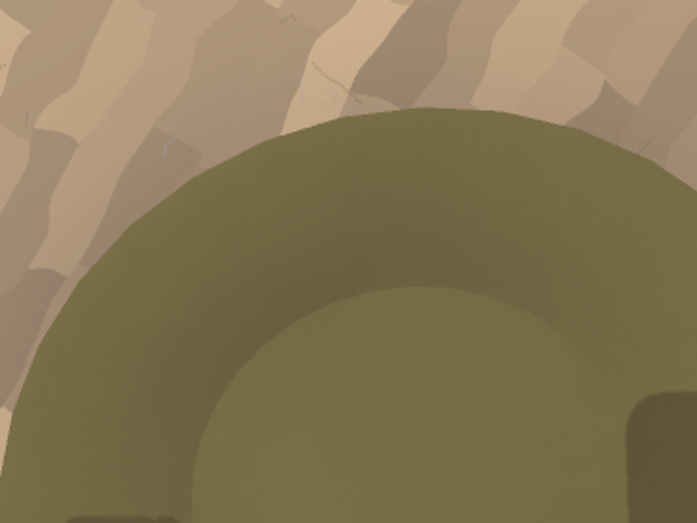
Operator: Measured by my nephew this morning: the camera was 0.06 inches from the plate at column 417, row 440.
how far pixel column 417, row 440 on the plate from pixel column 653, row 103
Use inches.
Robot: ~2.9 inches
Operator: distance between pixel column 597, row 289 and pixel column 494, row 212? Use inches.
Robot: ~0.9 inches
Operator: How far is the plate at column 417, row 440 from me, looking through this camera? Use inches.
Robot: Roughly 8 inches. The 0.06 inches figure must have the wrong number or unit.
